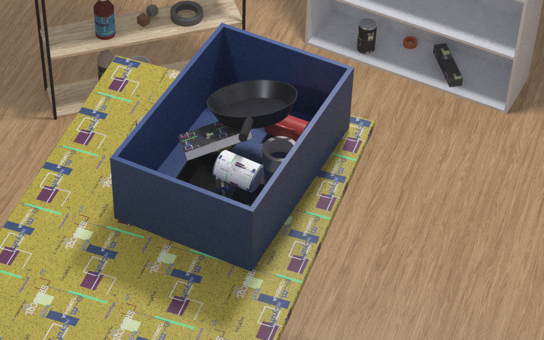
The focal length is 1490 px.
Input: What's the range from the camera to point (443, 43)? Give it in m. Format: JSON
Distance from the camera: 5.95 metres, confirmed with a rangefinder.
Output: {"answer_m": 5.95}
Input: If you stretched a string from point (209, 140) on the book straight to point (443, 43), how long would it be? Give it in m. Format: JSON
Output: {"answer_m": 2.02}
